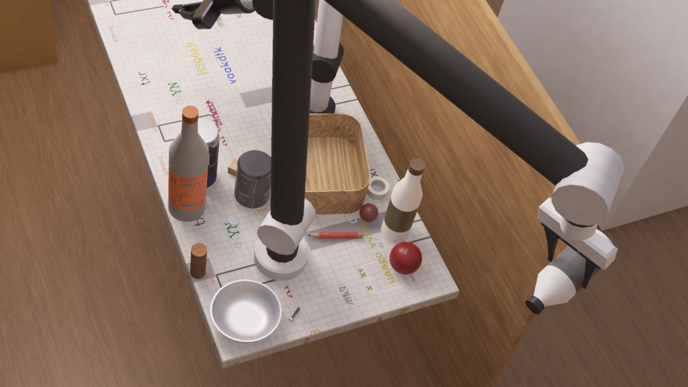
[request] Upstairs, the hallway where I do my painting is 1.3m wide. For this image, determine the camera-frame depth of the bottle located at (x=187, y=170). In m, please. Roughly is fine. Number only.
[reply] 1.9
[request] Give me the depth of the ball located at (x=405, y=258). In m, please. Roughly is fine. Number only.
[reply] 2
